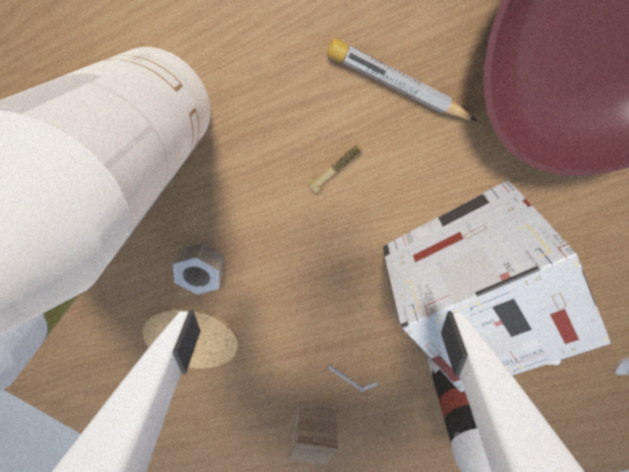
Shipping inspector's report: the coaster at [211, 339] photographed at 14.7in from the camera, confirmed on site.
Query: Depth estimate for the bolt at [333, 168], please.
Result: 9.8in
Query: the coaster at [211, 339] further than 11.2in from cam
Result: yes
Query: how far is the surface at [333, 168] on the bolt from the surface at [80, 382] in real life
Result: 16.8in
